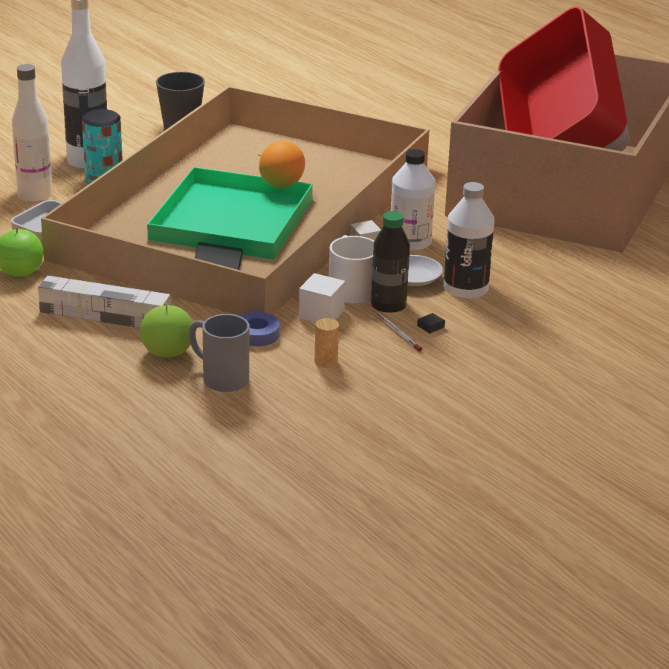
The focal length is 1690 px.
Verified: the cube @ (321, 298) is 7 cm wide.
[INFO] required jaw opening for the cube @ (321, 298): 7 cm
